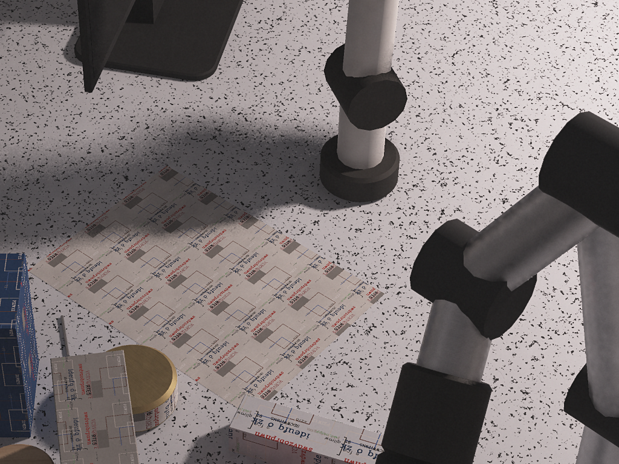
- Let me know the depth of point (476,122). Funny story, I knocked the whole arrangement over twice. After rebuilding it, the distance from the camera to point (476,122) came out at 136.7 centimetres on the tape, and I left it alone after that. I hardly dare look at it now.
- 136.7 centimetres.
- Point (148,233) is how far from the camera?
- 126.1 centimetres.
